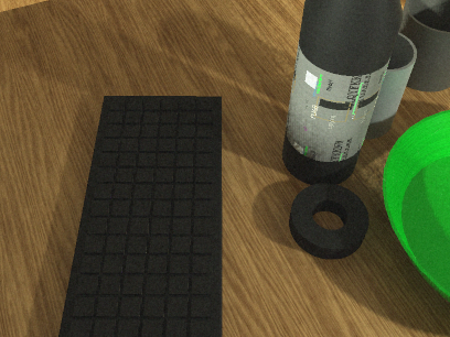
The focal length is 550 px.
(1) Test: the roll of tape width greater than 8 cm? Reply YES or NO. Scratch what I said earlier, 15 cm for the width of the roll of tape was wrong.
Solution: NO.
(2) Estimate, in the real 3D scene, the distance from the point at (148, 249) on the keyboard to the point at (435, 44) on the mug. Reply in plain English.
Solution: Roughly 37 cm.
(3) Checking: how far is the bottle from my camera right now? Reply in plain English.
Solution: Around 41 cm.
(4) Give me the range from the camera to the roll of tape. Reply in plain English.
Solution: 49 cm or so.
